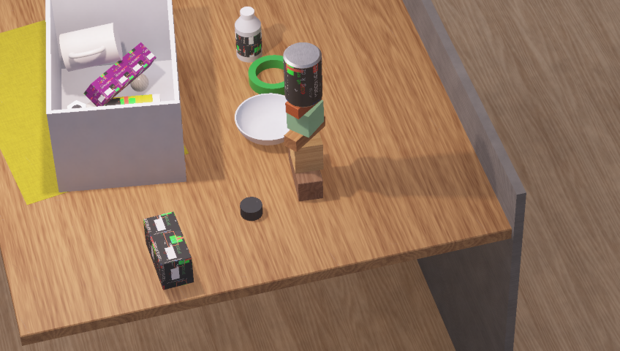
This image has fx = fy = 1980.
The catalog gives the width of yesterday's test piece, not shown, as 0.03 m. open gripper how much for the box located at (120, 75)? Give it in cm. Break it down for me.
Depth ~ 410.6 cm
Opposite edges: (112, 65), (127, 84)
Apparent size = sqrt((127 - 112)**2 + (84 - 65)**2) = 24 px
Physical size = depth * apparent size / focal length = 410.6 * 24 / 1980 = 5.0 cm
